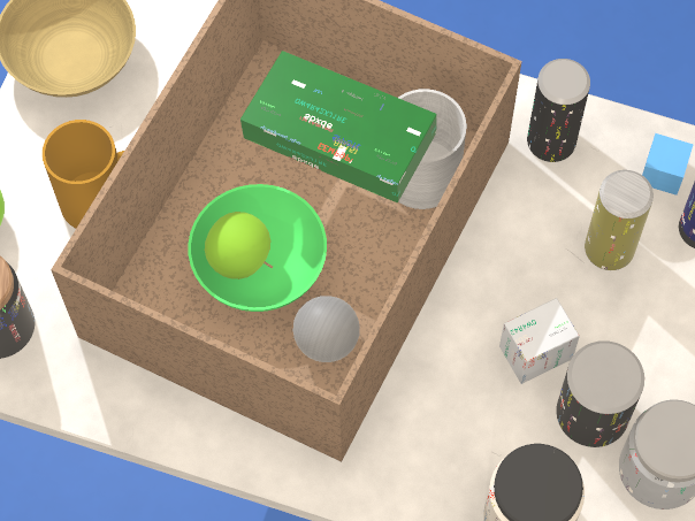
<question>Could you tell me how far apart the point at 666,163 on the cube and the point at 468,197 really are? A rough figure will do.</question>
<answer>0.2 meters</answer>
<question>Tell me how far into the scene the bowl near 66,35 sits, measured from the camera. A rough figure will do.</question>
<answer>1.9 meters</answer>
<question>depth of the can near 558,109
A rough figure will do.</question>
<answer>1.8 meters</answer>
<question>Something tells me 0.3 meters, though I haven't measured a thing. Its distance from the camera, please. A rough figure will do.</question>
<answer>1.8 meters</answer>
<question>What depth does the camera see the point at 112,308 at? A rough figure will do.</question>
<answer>1.7 meters</answer>
